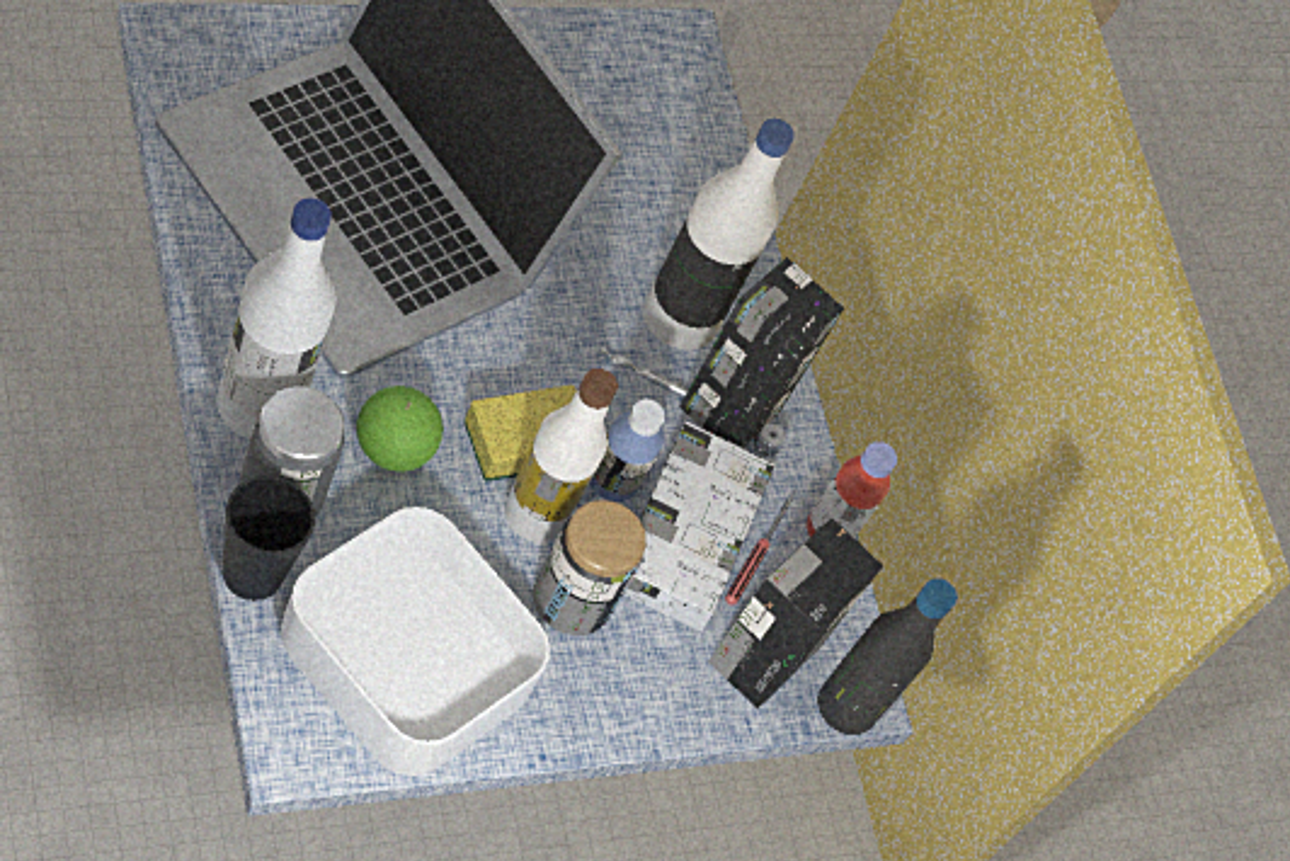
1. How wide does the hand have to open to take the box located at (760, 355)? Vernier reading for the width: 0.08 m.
0.08 m.
